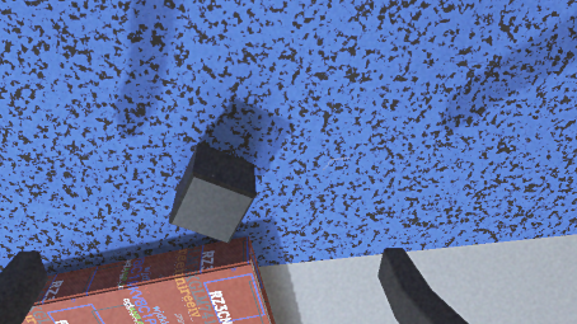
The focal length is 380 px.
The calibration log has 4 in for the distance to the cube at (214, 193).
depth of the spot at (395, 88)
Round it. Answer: The camera is 4 in from the spot at (395, 88).
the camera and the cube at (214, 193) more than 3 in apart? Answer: yes
